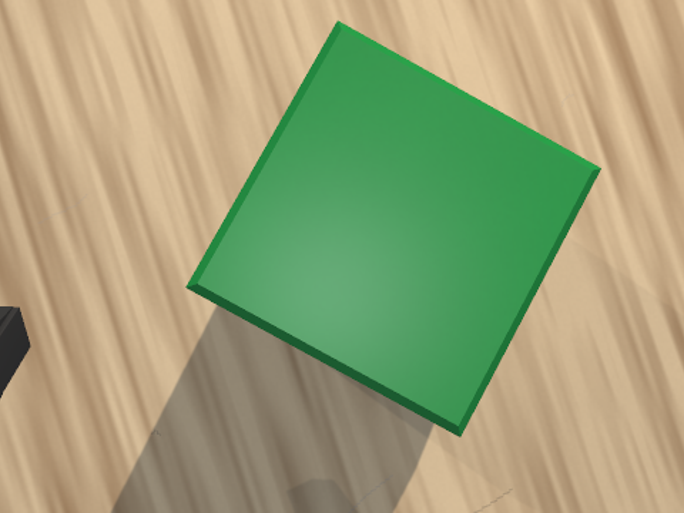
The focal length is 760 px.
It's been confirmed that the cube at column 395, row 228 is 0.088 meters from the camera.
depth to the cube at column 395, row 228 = 0.088 meters
